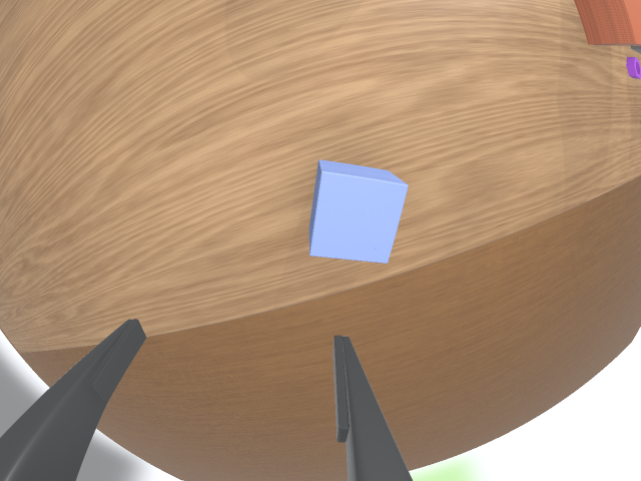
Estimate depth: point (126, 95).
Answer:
Roughly 10.5cm.
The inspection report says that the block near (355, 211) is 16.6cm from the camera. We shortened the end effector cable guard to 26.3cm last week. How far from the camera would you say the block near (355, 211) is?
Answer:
16.6cm.
